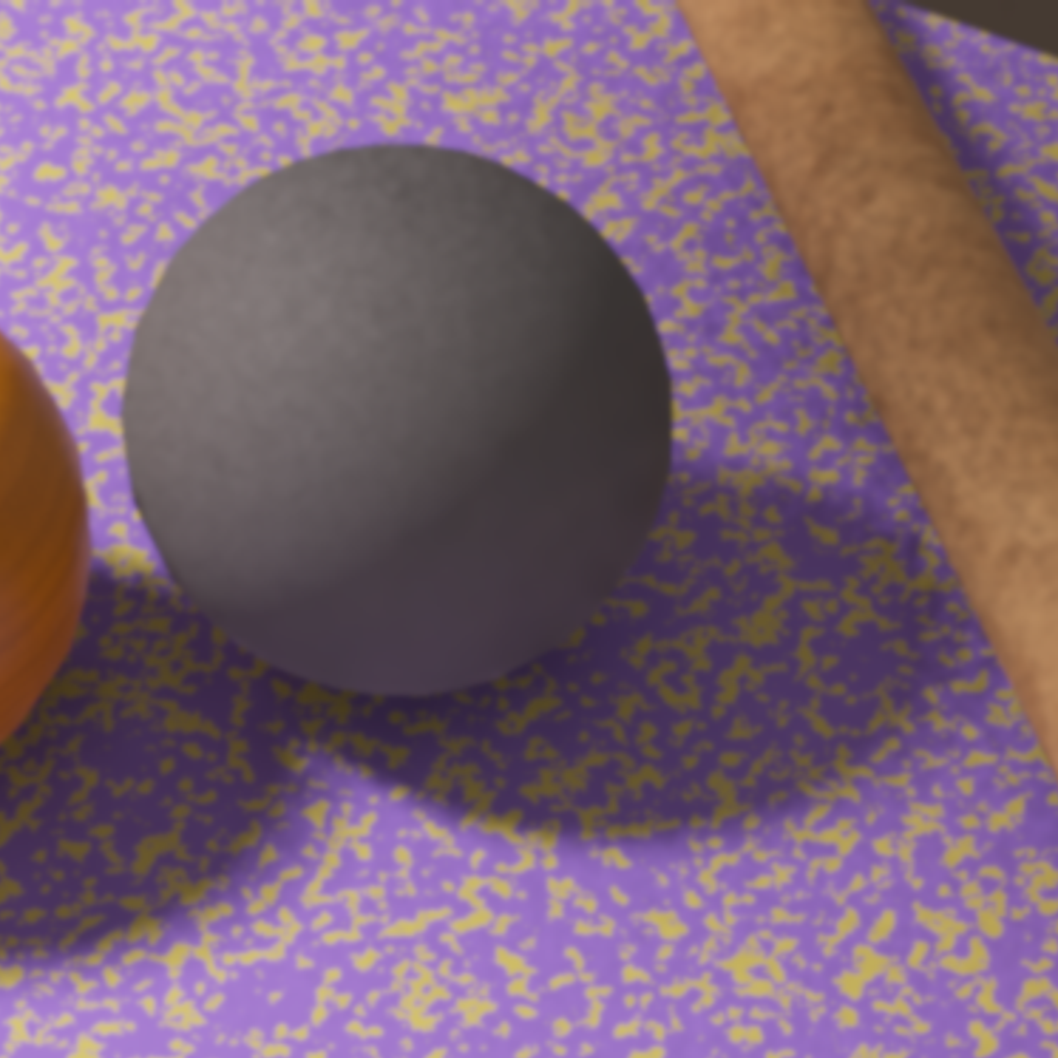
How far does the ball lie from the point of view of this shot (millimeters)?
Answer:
447 millimeters
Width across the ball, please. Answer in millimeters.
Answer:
65 millimeters
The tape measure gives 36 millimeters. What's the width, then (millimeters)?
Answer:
36 millimeters
